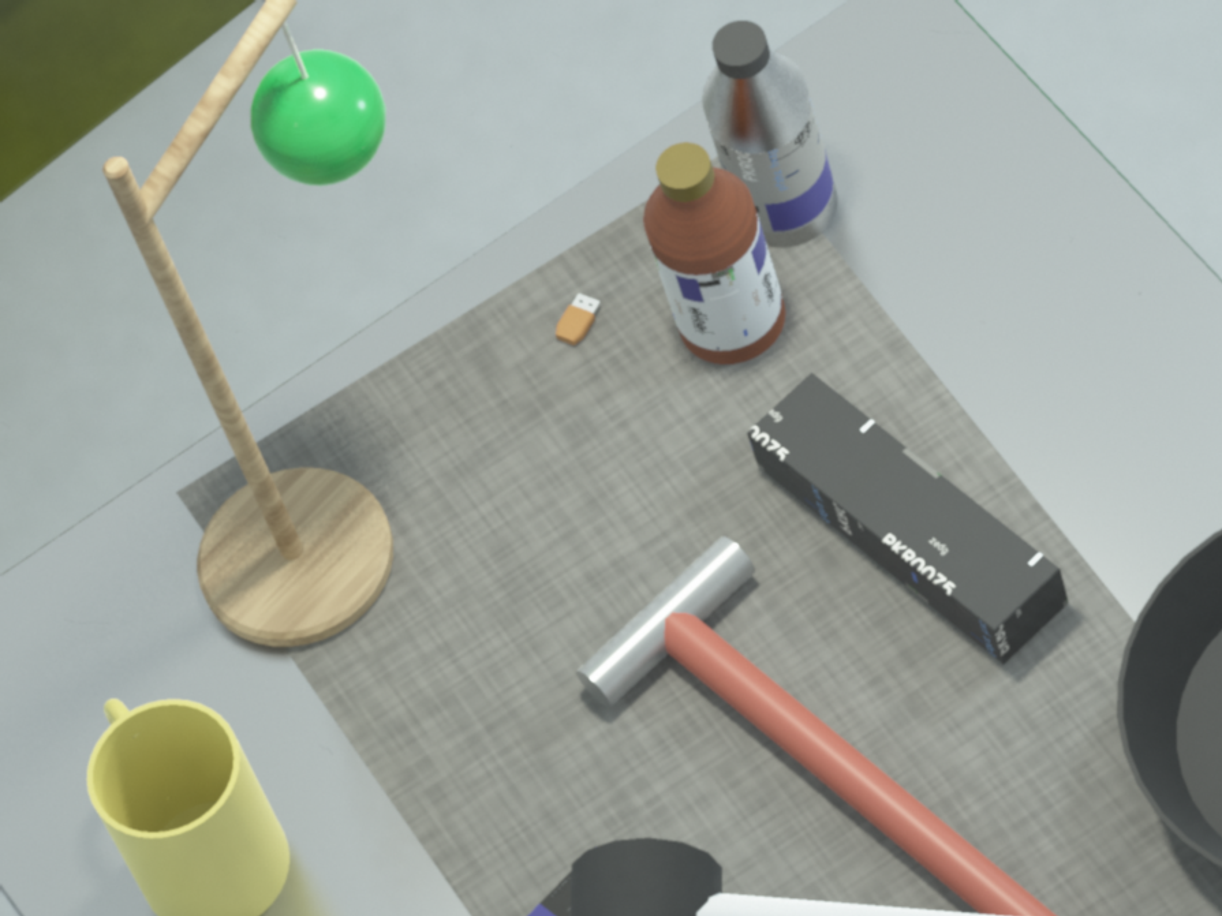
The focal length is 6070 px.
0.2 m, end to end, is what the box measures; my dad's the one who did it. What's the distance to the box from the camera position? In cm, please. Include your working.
Real size ≈ 20.0 cm (as stated)
Edges: (773, 408), (1043, 626)
Apparent size = √((1043 - 773)² + (626 - 408)²) = 347 px
Depth = focal length · real size / apparent size = 6070 · 20.0 / 347 = 349.9 cm
